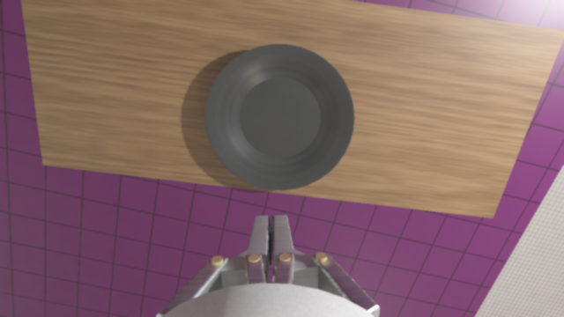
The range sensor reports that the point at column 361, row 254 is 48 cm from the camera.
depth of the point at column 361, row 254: 48 cm
